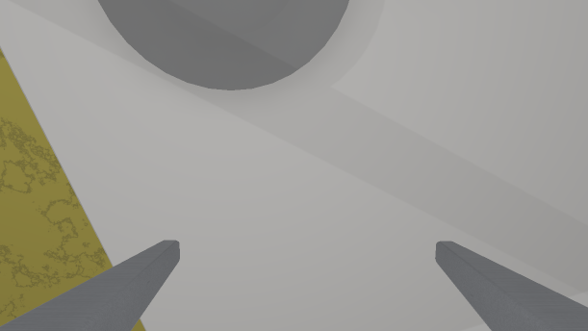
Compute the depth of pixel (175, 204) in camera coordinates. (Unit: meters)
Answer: About 0.329 metres from the camera.
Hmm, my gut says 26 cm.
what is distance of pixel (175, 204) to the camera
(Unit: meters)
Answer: 0.329 metres or so.
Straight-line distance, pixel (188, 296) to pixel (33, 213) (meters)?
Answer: It's about 1.012 metres.
